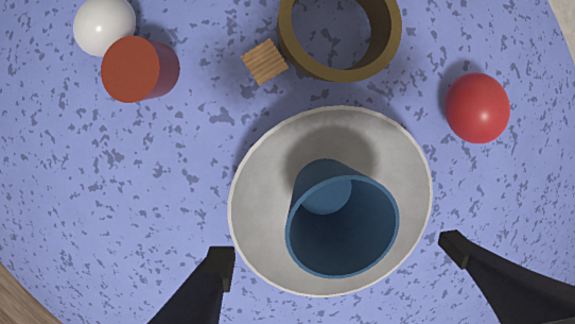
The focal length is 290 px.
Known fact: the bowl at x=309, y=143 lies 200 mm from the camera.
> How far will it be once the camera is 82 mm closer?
118 mm
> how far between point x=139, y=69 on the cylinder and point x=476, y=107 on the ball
approximately 207 mm
